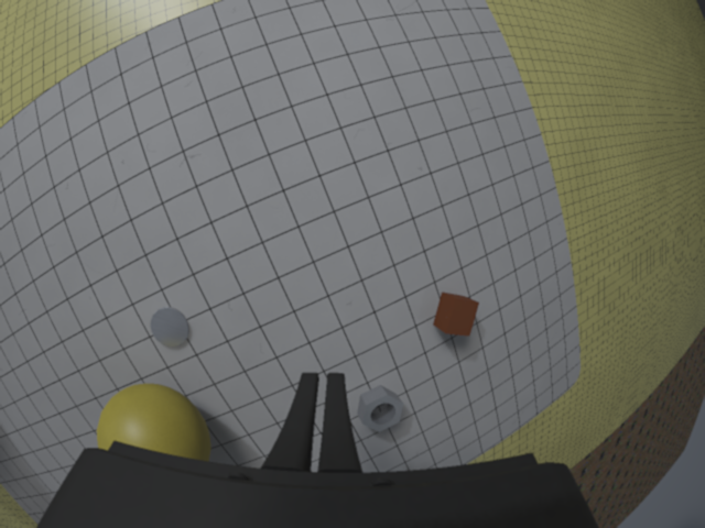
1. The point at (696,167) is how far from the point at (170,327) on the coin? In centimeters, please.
68.6 centimeters
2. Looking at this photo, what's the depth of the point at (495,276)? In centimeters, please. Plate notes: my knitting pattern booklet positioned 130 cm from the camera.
21.9 centimeters
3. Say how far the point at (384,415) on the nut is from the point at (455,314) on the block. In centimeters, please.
8.3 centimeters
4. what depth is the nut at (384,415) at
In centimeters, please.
20.8 centimeters
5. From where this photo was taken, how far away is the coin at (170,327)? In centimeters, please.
16.9 centimeters
